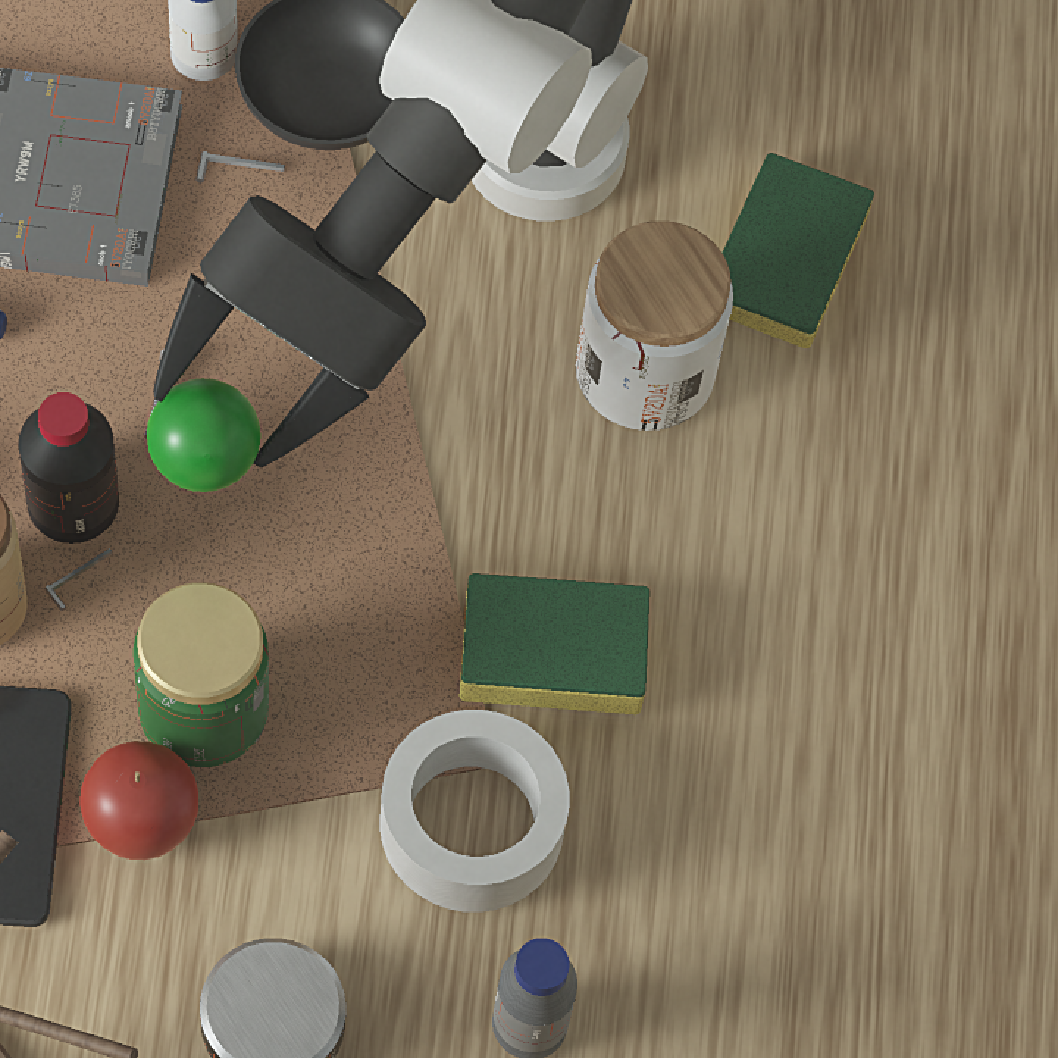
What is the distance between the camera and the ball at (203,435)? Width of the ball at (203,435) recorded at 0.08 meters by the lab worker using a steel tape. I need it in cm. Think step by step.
Actual size = 8.0 cm (from the question)
Endpoints: (147, 434), (259, 434)
Size in the image = 259 - 147 = 112 px
Focal length ~ 3540 px
Depth = focal length * actual size / size in the image = 3540 * 8.0 / 112 = 252.9 cm
